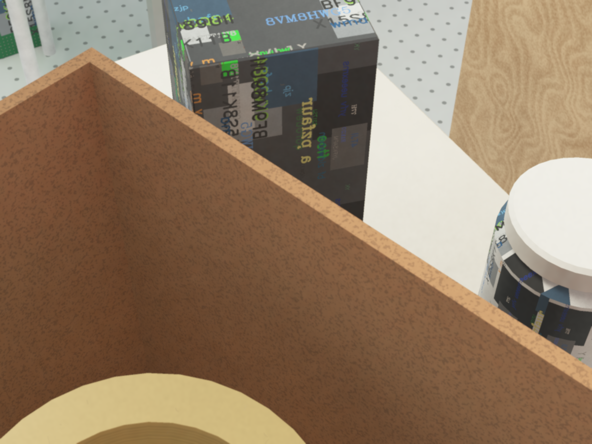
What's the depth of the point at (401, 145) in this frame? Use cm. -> 61.8
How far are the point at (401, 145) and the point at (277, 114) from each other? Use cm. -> 26.2
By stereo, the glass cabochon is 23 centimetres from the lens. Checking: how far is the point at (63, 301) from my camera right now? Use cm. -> 38.1
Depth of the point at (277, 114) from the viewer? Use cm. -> 36.7
